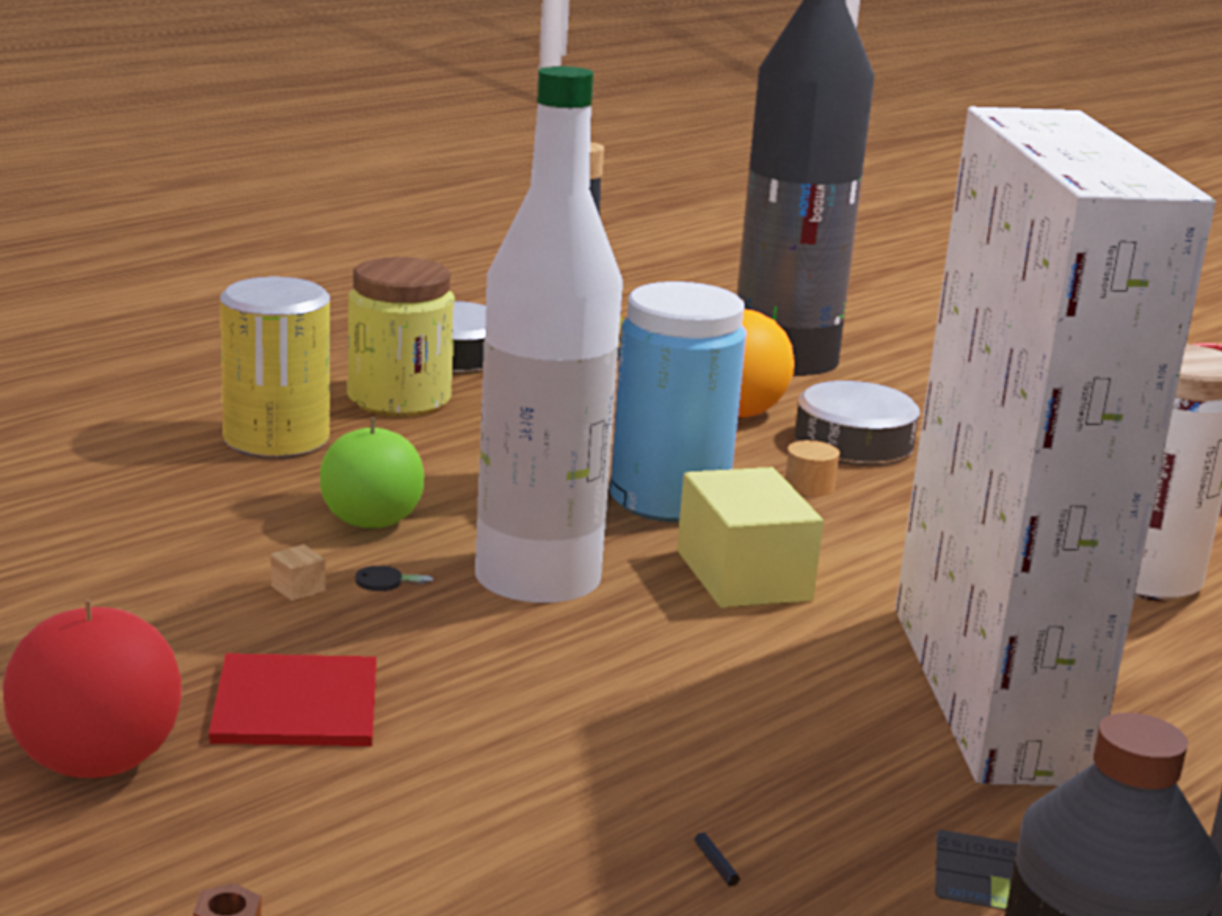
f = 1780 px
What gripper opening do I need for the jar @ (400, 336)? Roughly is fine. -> 7cm
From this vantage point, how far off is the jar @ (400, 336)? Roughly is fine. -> 127cm
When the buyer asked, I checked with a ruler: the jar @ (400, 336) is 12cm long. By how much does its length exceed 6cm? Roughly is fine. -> 6cm
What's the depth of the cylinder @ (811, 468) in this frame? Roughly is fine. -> 123cm
